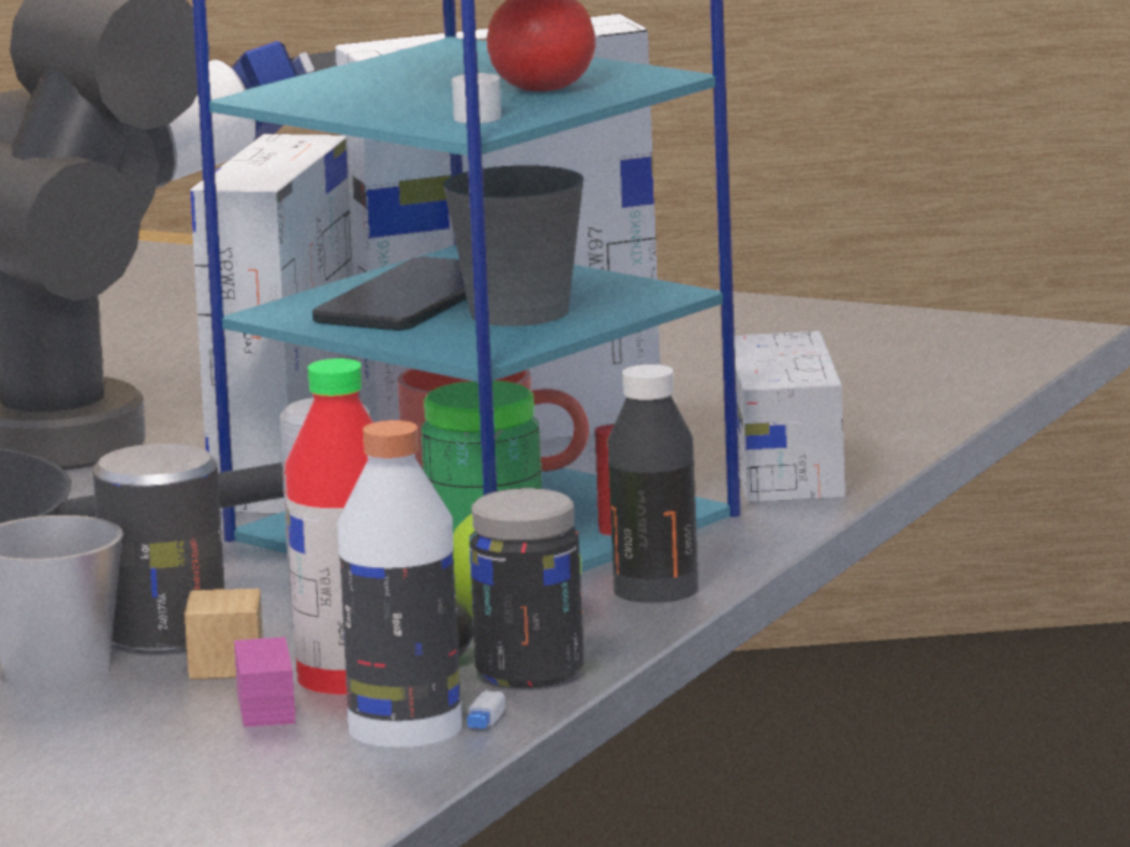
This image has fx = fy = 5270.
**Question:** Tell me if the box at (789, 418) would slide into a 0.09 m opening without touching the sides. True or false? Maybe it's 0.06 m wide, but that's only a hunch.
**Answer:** True

